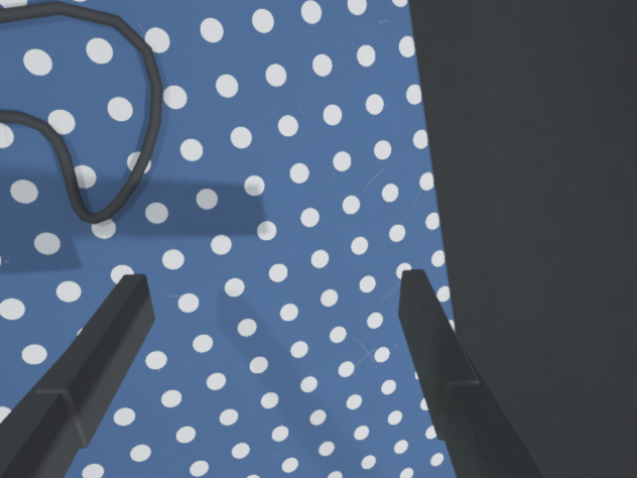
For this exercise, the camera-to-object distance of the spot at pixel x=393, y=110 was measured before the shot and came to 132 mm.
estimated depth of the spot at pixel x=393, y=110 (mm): 132
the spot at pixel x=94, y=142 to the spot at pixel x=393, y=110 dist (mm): 85
